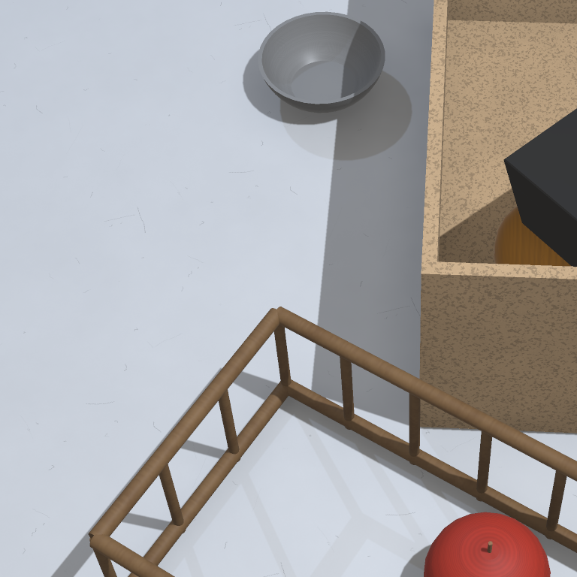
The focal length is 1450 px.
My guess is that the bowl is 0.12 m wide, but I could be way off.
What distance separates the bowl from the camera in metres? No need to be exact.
~1.13 m

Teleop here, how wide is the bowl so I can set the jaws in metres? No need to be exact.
~0.1 m

